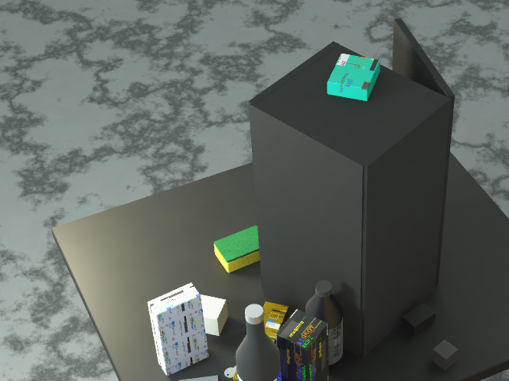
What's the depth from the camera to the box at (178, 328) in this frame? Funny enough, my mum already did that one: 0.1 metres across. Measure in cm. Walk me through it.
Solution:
Physical size = 10.0 cm (from the question)
Edges: (153, 334), (203, 325)
Size in the image = √((203 - 153)² + (334 - 325)²) = 51 px
Focal length ≈ 1140 px
Depth = focal length × physical size / size in the image = 1140 × 10.0 / 51 = 223.5 cm
